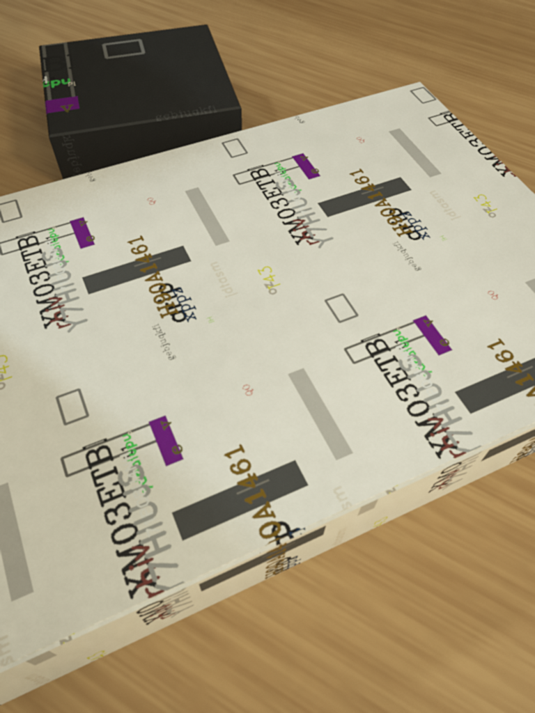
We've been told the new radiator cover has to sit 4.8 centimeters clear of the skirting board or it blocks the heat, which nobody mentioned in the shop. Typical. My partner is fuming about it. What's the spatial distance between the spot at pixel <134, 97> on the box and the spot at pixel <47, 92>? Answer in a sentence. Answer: From the spot at pixel <134, 97> on the box to the spot at pixel <47, 92> it is 4 centimeters.
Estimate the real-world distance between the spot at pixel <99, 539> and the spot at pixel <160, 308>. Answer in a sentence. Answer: A string stretched from the spot at pixel <99, 539> to the spot at pixel <160, 308> would measure 7.7 centimeters.
